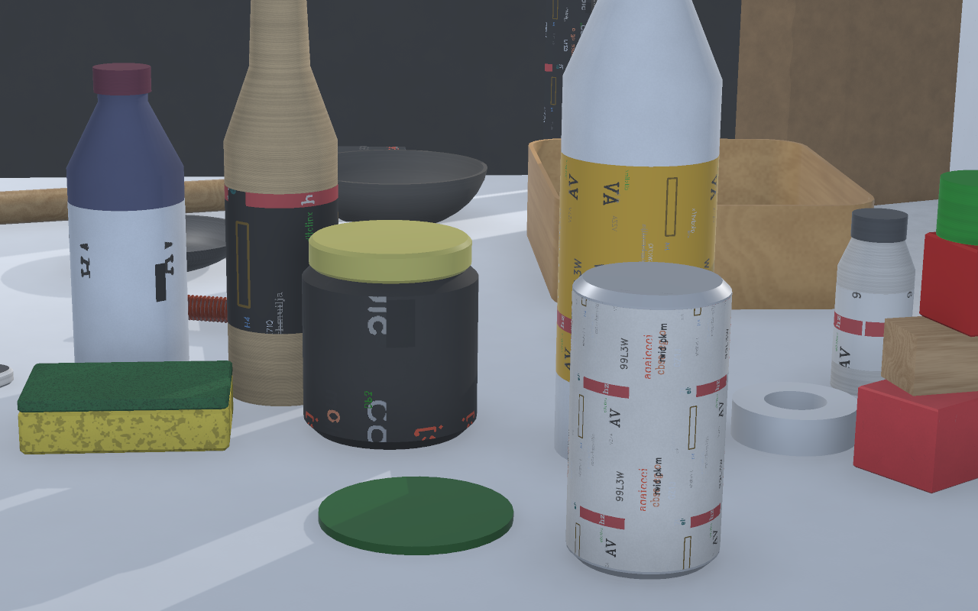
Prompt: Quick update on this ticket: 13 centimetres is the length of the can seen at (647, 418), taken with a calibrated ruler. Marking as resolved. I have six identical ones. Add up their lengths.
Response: 78 centimetres

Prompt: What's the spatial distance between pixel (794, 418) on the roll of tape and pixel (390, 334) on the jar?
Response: 20 centimetres

